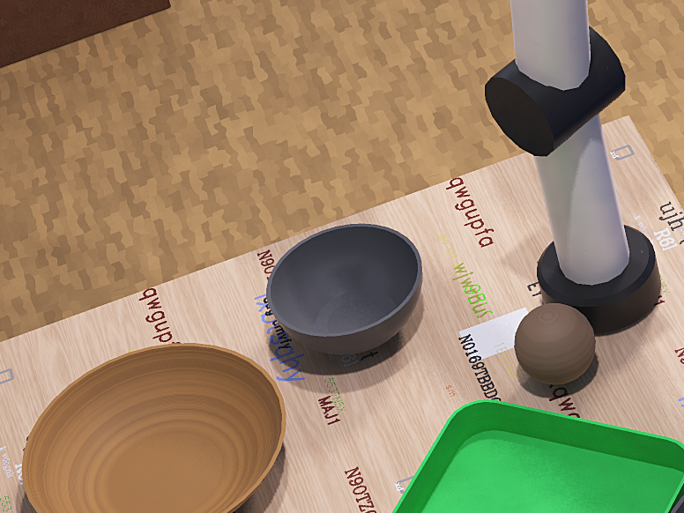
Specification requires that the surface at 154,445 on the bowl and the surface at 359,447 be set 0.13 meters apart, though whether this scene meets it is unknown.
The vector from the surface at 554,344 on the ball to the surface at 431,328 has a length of 0.14 meters.
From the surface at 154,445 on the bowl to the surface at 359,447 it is 0.15 meters.
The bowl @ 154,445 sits 2.24 meters from the camera.
